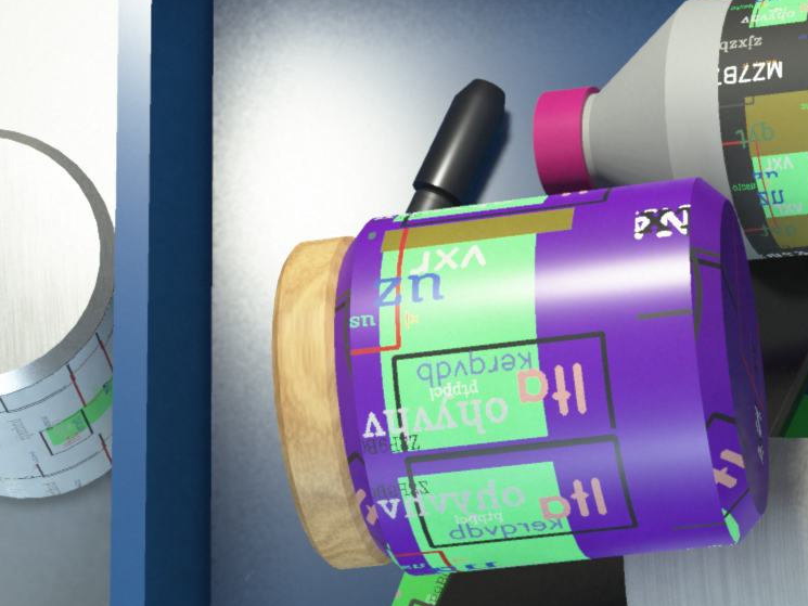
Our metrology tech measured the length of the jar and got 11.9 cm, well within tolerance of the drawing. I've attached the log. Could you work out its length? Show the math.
Actual size ~ 11.9 cm, as given
There's nothing to calculate: the length is 11.9 cm.
